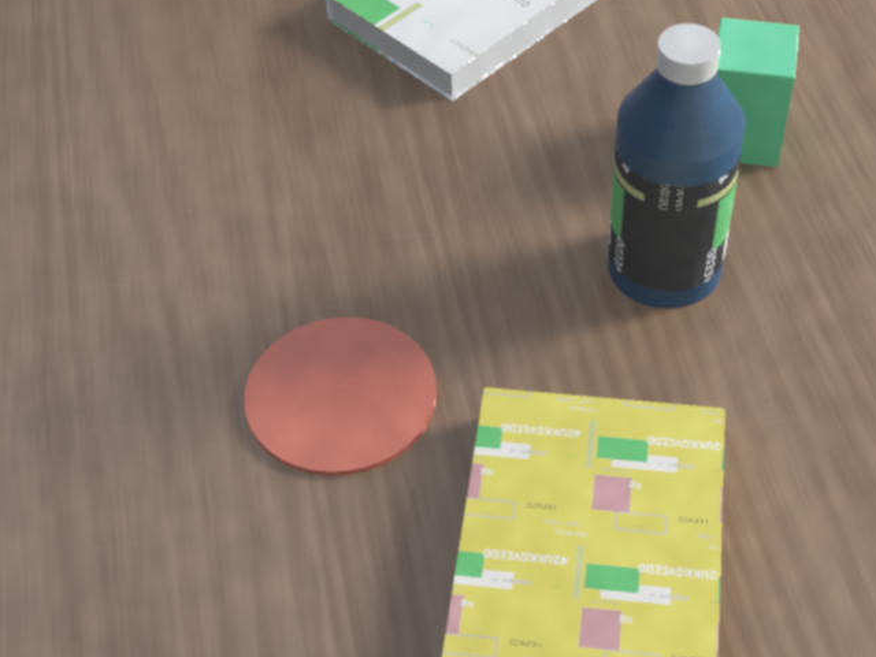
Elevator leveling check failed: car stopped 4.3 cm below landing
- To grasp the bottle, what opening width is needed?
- around 6.2 cm
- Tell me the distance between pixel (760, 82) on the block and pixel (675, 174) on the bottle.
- around 13.4 cm
